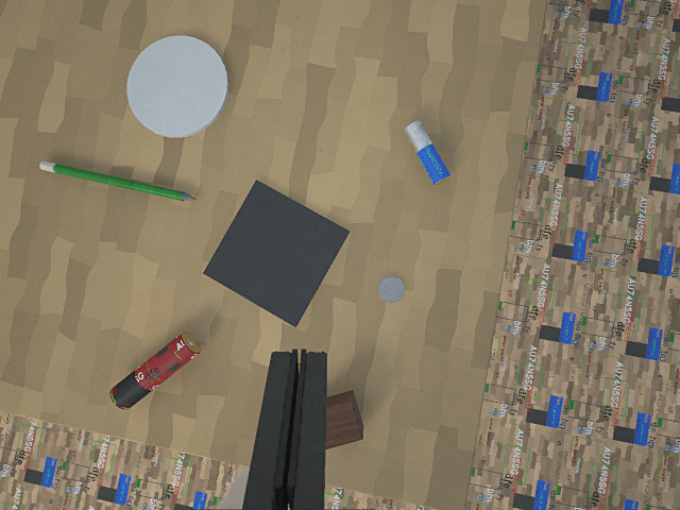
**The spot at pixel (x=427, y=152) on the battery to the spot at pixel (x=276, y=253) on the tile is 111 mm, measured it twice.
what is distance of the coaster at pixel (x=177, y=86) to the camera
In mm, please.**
265 mm

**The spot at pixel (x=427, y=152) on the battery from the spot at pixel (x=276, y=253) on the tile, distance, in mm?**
111 mm

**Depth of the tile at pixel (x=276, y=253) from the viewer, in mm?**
255 mm

